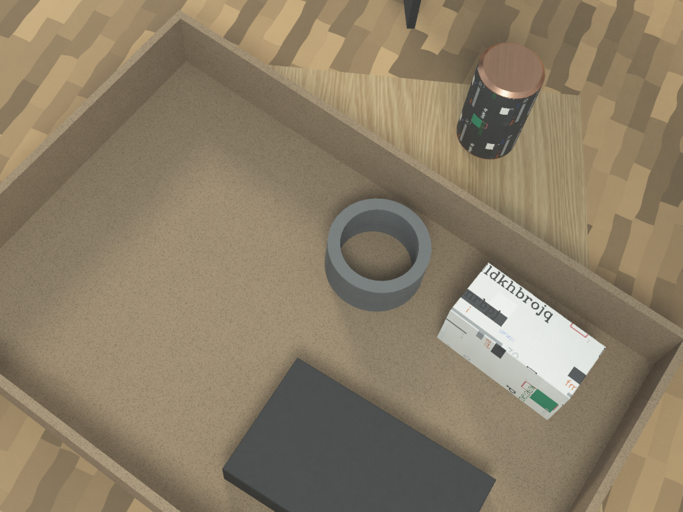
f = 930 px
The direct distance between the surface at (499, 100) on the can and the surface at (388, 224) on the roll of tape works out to 6.4 inches.
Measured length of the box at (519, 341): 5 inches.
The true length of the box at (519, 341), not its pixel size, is 5 inches.
